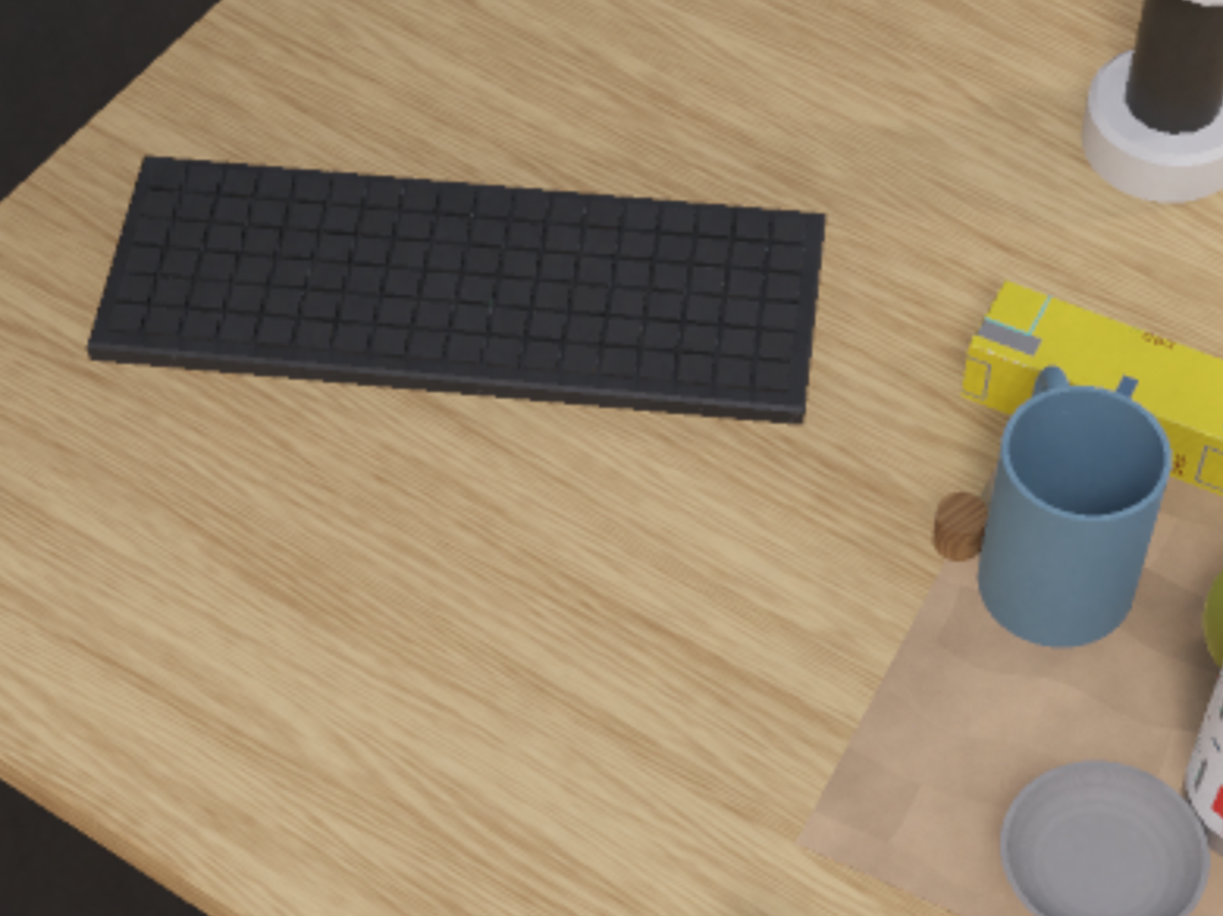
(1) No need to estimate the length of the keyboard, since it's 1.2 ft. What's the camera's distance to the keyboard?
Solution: ~4.3 ft
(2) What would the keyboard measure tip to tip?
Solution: 1.2 ft
